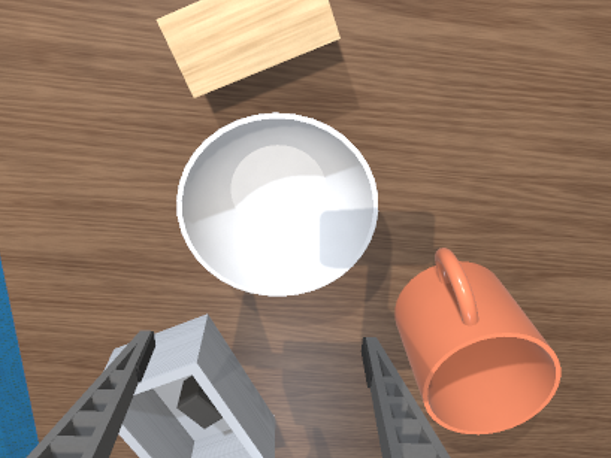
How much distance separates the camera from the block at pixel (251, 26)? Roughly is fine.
24 centimetres
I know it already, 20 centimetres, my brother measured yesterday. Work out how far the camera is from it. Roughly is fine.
20 centimetres
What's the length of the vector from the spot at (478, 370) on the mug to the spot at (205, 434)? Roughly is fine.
21 centimetres
